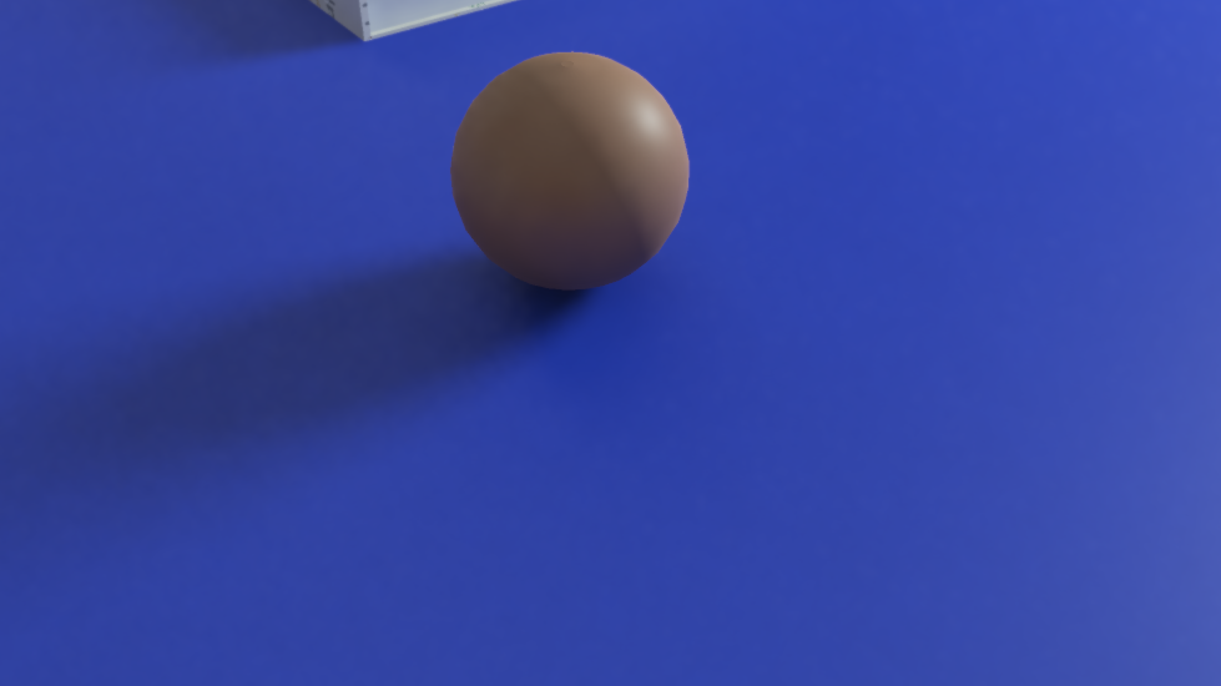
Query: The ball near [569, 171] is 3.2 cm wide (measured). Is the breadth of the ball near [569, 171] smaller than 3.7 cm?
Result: Yes
